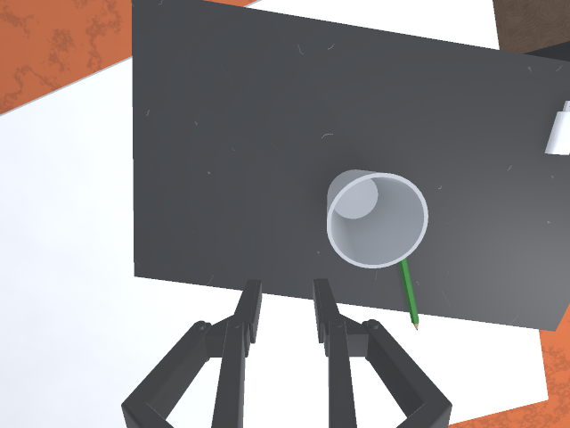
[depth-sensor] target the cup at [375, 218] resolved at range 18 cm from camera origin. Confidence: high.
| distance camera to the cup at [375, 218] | 18 cm |
